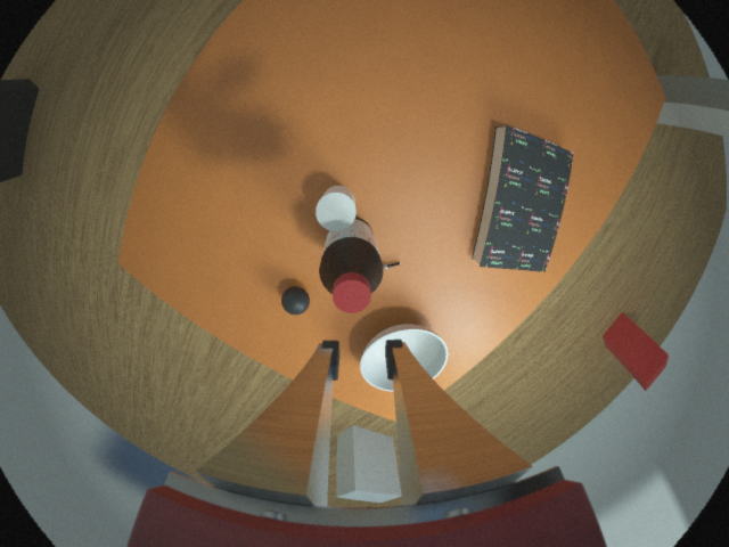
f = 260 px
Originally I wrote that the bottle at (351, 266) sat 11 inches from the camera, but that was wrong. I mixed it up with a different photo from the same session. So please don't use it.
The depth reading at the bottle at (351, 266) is 8.3 inches.
